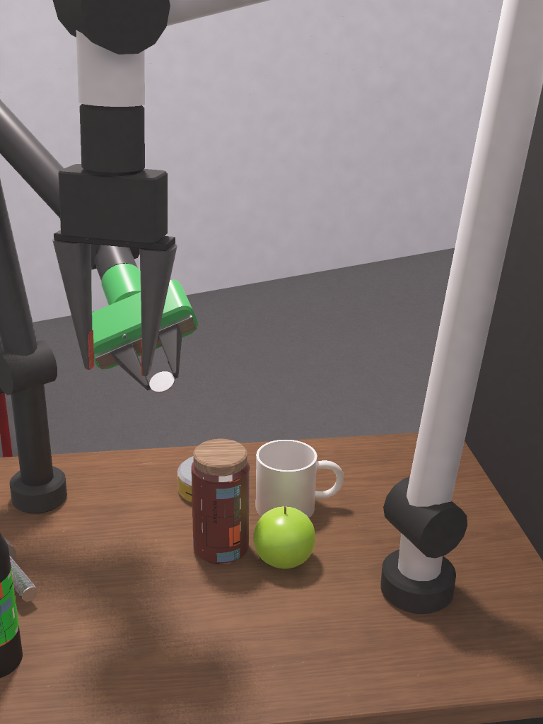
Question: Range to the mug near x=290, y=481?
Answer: 45.2 inches.

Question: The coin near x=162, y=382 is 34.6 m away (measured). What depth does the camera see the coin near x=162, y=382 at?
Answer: 34.6 m can't be right. It looks like about 34.6 inches.

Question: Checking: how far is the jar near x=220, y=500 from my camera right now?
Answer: 41.5 inches.

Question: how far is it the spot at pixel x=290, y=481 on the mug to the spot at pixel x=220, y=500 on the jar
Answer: 5 inches.

